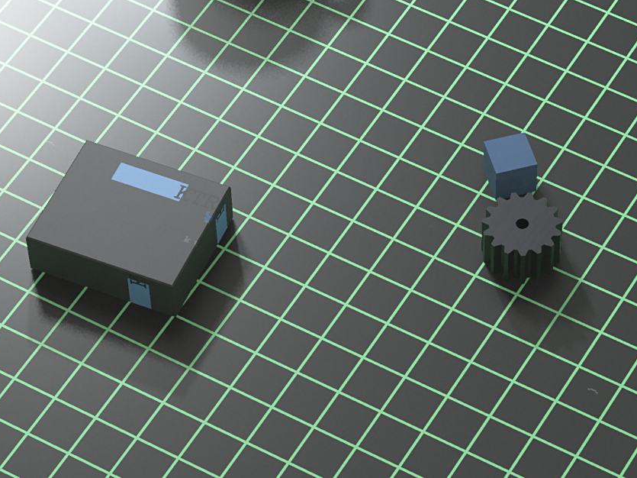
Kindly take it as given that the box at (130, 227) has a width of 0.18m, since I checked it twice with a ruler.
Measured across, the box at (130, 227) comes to 0.18m.
